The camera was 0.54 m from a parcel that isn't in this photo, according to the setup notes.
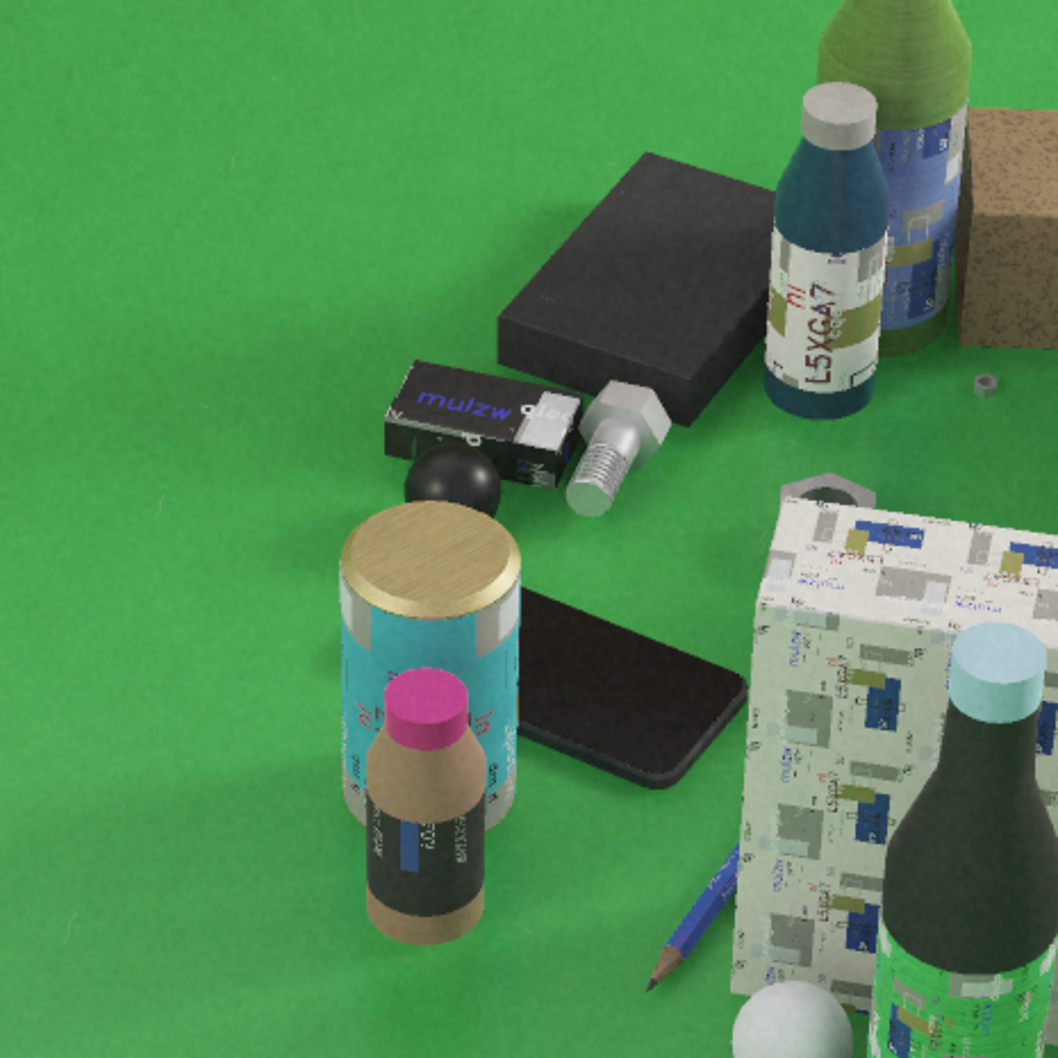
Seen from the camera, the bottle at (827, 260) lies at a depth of 1.88 m.
